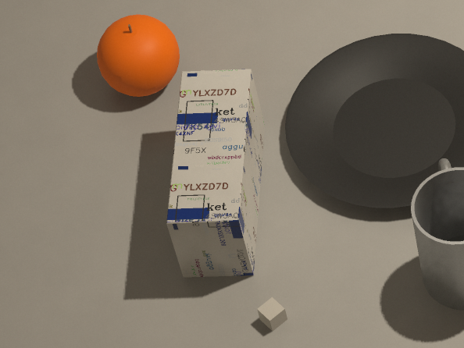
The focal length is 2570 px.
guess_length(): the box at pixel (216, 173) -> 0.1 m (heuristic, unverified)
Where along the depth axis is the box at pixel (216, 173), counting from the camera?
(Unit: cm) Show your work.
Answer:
True span ≈ 19.3 cm
Endpoints: (208, 276), (223, 70)
Span in pixels = √((223 - 208)² + (276 - 70)²) = 207 px
Depth = focal length × true span / span in pixels = 2570 × 19.3 / 207 = 239.6 cm
